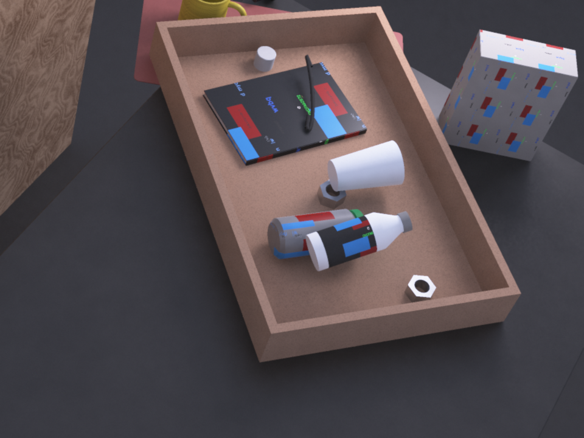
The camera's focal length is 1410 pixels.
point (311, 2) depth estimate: 3.5 metres.
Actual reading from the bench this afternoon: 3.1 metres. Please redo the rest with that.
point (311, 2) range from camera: 3.1 metres.
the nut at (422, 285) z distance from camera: 1.9 metres.
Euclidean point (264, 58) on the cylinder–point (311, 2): 1.1 metres.
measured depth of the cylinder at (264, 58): 2 metres.
